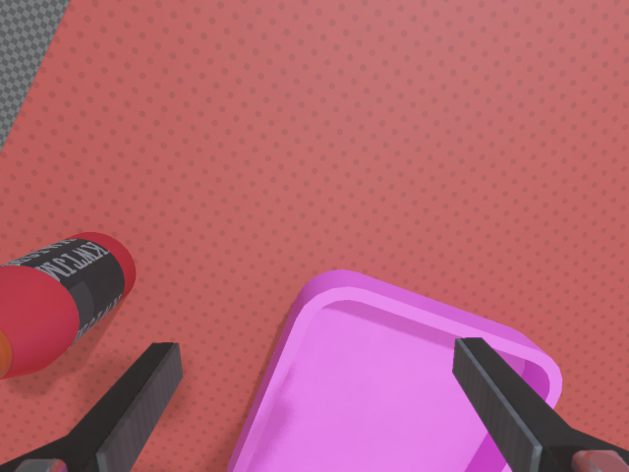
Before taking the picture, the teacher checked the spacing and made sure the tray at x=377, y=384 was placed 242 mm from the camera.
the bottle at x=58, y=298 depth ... 150 mm
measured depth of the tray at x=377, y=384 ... 242 mm
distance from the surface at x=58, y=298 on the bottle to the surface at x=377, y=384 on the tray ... 191 mm
